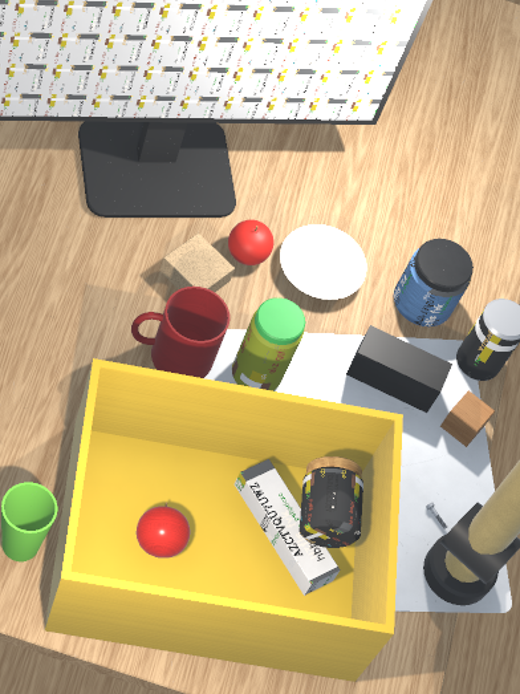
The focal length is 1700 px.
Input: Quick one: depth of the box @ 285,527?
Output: 2.19 meters
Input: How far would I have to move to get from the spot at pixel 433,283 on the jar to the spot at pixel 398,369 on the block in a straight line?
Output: 0.13 meters
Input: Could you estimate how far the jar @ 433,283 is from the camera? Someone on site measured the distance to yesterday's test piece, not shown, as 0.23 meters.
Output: 2.36 meters
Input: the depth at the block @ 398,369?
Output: 2.33 meters
